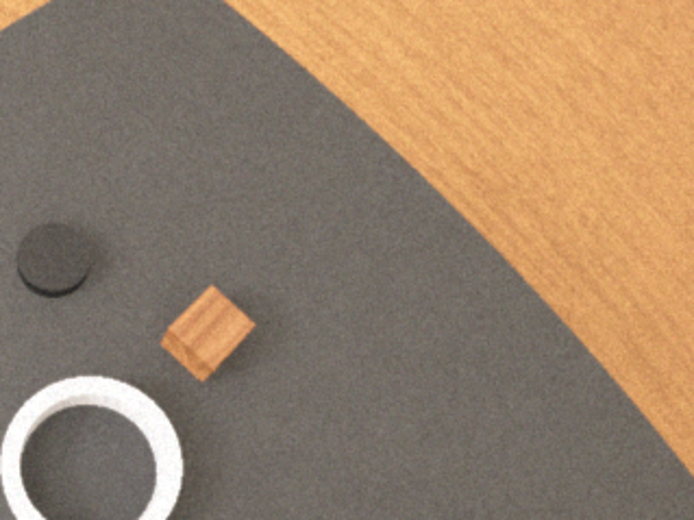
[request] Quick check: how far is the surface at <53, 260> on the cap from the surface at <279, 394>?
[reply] 0.154 meters or so.
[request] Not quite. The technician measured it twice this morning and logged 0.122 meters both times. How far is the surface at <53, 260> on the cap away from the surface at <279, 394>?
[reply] Straight line: 0.122 meters.
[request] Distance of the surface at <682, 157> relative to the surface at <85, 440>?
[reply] 1.672 meters
